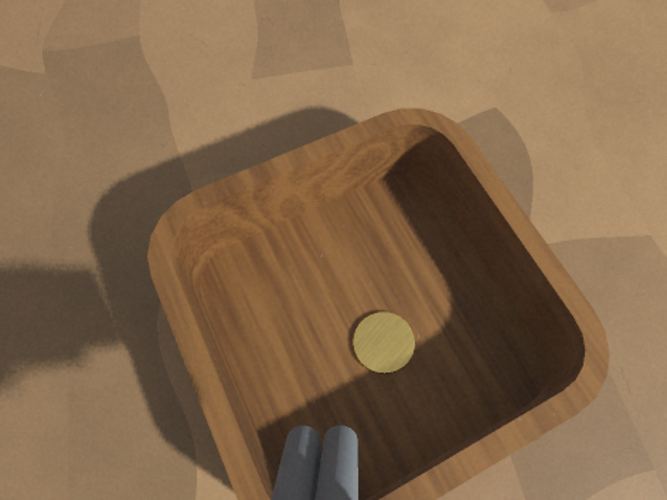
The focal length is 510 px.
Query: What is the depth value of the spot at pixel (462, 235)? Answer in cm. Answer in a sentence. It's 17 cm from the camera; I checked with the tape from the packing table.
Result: In camera coordinates, the spot at pixel (462, 235) has a depth of 17 centimetres.
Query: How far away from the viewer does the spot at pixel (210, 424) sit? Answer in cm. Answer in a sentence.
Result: Along the camera's viewing axis, the spot at pixel (210, 424) is 12.3 centimetres out.
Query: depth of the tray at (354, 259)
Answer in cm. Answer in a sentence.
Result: The camera is separated from the tray at (354, 259) by 16.8 centimetres.
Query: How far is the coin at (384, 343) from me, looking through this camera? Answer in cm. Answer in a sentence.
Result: The coin at (384, 343) is at a depth of 15.5 centimetres.
